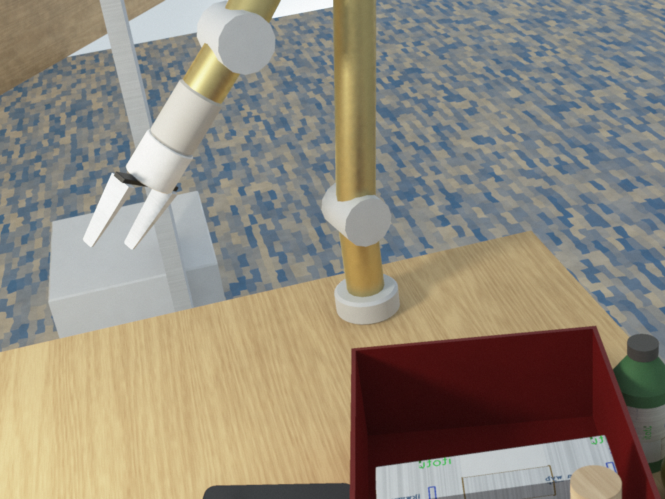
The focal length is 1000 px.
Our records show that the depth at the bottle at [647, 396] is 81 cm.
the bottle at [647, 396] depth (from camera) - 81 cm
